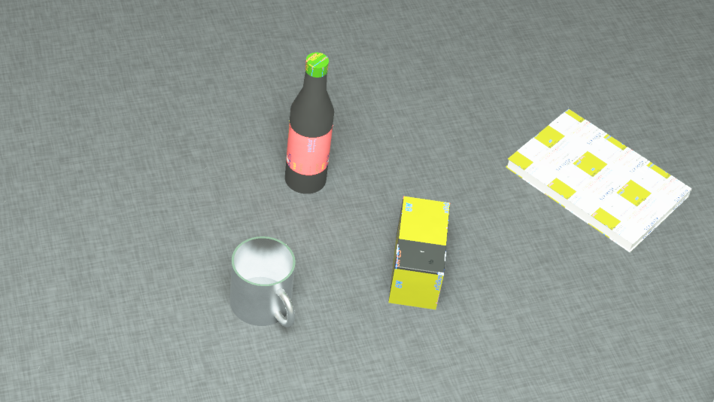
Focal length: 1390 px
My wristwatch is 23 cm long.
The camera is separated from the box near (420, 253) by 183 cm.
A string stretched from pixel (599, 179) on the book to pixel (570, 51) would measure 29 cm.
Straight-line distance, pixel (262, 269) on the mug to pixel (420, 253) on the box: 21 cm.
